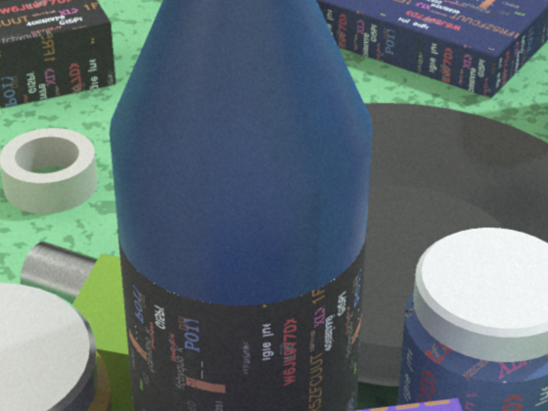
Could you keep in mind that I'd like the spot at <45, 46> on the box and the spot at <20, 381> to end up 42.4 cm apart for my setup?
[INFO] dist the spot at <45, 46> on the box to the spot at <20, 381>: 32.7 cm.
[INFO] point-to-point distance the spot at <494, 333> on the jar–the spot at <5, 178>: 31 cm.
